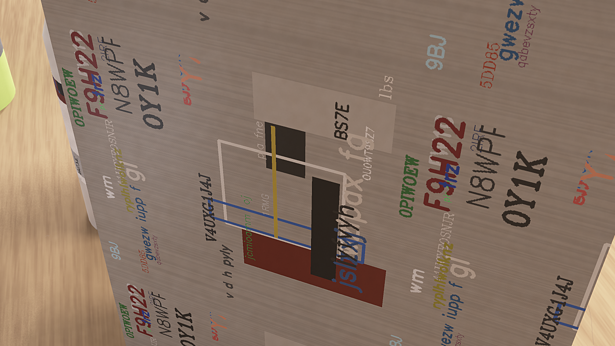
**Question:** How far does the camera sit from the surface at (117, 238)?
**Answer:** 0.326 metres

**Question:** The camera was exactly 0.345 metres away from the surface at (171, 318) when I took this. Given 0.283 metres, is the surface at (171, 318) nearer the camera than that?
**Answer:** no

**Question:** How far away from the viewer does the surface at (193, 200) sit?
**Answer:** 0.286 metres

